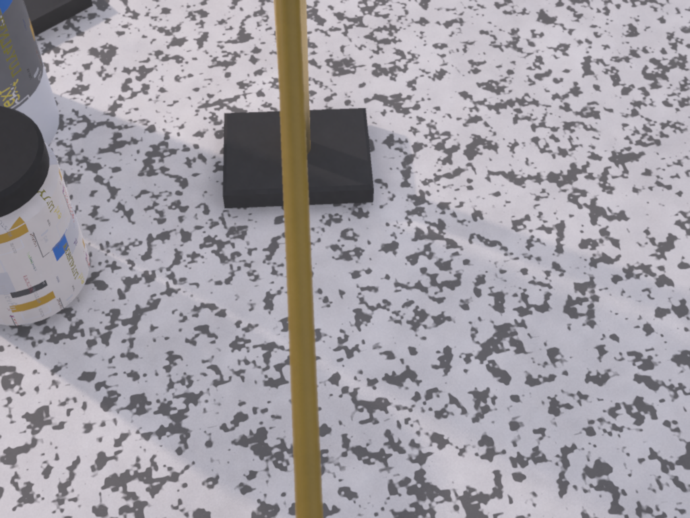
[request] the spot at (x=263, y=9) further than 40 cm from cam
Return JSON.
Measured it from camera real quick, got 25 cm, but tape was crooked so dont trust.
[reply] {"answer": true}
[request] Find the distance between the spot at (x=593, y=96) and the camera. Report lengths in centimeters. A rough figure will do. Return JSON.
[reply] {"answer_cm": 60}
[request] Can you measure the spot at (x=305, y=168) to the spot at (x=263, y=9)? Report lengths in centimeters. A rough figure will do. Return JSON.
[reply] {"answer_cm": 42}
